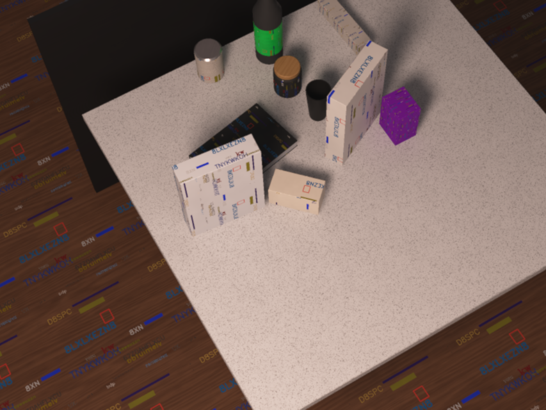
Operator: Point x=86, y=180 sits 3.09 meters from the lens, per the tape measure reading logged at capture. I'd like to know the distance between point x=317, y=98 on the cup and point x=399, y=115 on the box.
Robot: It comes to 0.22 meters.
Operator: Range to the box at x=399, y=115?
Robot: 2.16 meters from the camera.
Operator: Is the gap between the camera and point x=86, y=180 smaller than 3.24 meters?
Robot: yes
